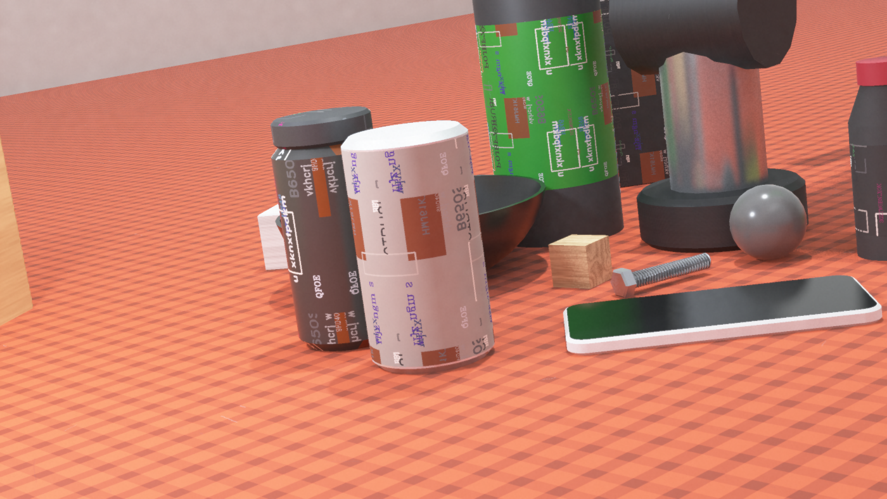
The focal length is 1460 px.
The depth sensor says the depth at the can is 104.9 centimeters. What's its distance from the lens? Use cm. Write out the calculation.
Distance = 104.9 cm (your figure)
Answer: 104.9 cm
